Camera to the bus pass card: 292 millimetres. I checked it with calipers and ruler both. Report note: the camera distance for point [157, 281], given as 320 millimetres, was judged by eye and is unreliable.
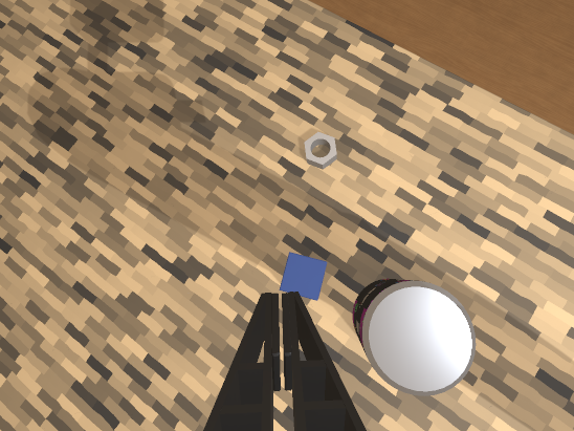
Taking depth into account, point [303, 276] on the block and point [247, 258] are 74 millimetres apart.
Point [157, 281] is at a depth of 367 millimetres.
